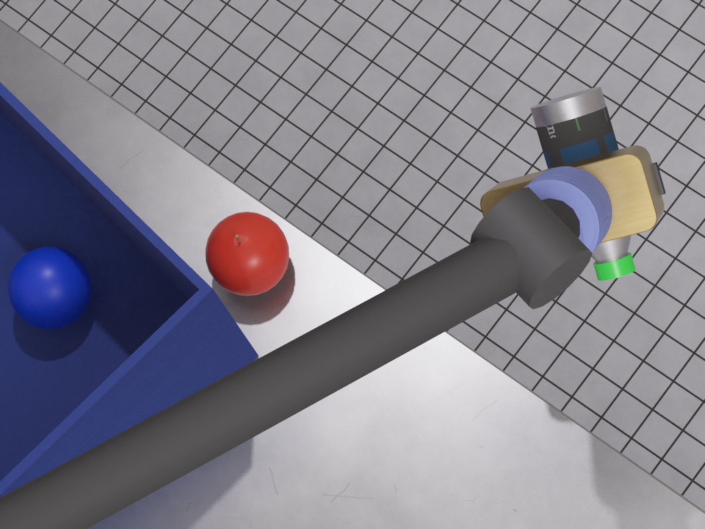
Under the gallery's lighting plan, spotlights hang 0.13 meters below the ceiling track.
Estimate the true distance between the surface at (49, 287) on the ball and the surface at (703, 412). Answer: Estimated: 1.02 meters.
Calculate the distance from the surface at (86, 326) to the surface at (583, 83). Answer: Around 1.05 meters, point to point.
